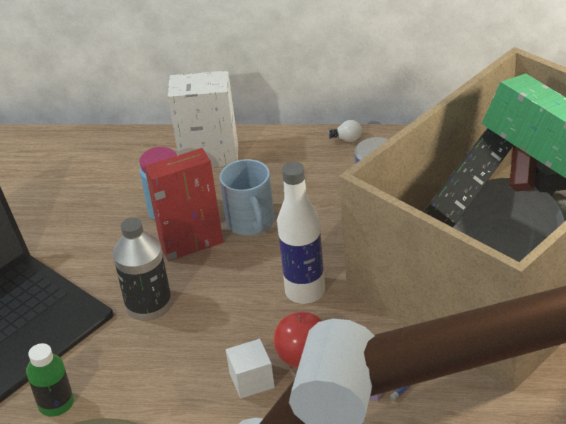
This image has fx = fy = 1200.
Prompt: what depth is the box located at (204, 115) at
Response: roughly 1.95 metres

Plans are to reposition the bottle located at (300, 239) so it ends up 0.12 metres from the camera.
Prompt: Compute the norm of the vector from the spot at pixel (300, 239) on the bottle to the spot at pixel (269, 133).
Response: roughly 0.45 metres

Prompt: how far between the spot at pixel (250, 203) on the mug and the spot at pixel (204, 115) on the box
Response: roughly 0.2 metres

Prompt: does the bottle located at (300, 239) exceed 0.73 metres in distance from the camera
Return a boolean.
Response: true

